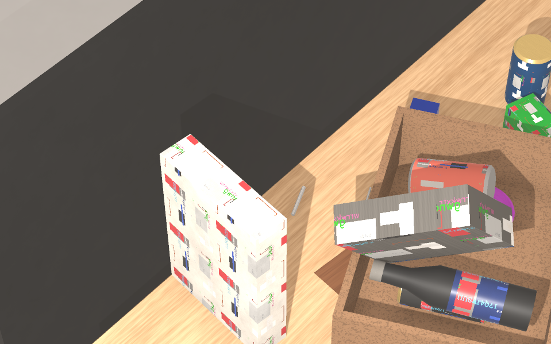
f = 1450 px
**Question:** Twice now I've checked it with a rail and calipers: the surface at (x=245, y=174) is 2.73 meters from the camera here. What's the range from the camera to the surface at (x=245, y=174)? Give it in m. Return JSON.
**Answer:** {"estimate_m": 2.73}

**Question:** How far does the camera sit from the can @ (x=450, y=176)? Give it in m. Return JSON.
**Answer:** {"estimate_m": 2.26}

